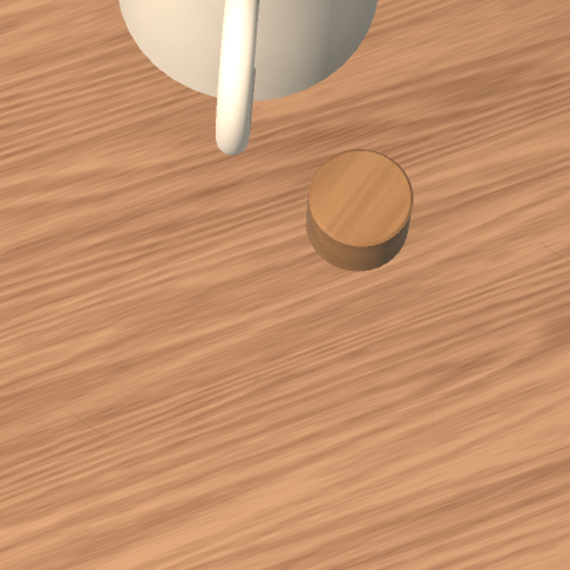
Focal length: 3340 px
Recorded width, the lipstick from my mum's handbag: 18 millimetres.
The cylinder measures 31 millimetres across.
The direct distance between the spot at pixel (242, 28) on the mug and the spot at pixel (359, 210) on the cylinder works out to 78 millimetres.
